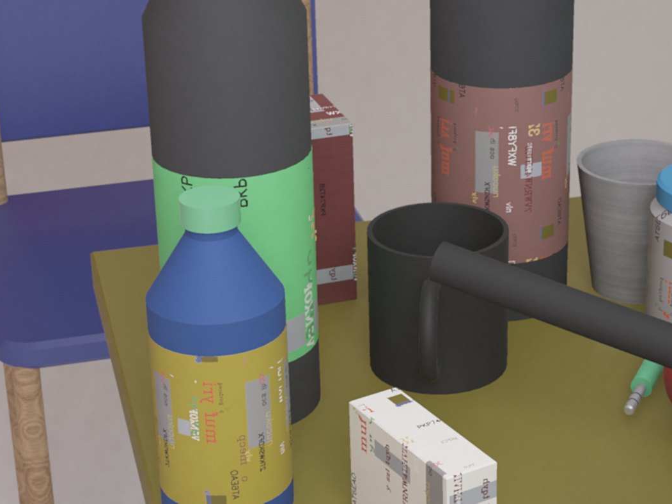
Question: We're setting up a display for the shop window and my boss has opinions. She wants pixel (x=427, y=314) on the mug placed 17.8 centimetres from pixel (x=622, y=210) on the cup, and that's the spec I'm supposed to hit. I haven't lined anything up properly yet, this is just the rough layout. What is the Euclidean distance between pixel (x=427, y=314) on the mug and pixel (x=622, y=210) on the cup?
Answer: Approx. 18.9 centimetres

